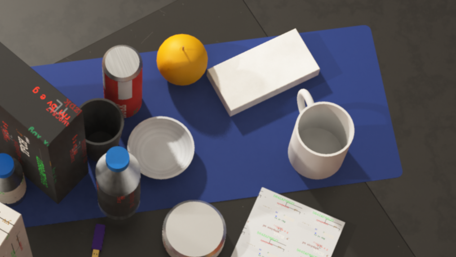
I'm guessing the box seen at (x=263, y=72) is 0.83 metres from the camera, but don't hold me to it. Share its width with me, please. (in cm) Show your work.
Depth ≈ 180.3 cm
Edge pixels: (252, 48), (274, 95)
Size in the image = sqrt((274 - 252)^2 + (95 - 48)^2) = 52 px
Focal length ≈ 1280 px
Actual size = depth * size in the image / focal length = 180.3 * 52 / 1280 = 7.3 cm
